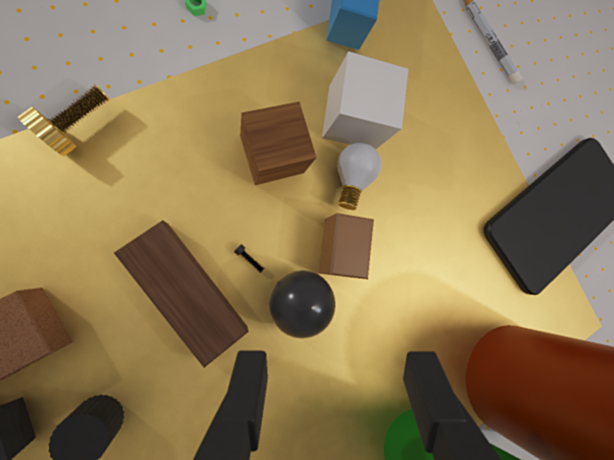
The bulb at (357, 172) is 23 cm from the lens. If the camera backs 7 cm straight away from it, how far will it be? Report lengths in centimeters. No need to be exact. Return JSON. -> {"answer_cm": 30}
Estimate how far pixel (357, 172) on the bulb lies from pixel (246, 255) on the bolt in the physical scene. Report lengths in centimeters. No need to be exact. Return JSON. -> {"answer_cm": 10}
